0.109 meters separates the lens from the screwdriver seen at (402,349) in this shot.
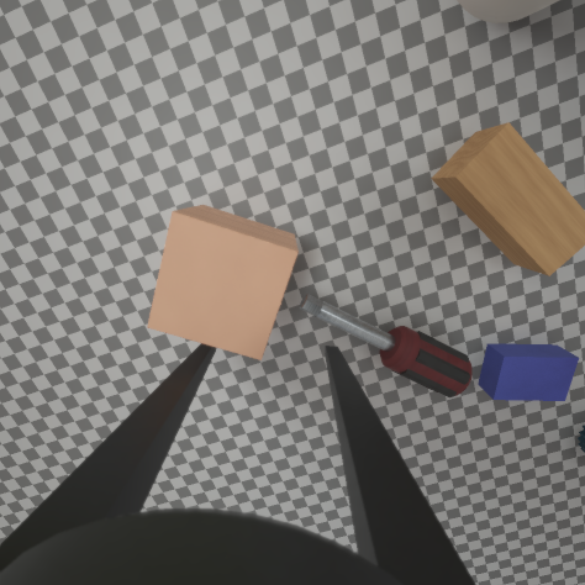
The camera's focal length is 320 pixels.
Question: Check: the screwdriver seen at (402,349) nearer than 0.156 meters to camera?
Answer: yes

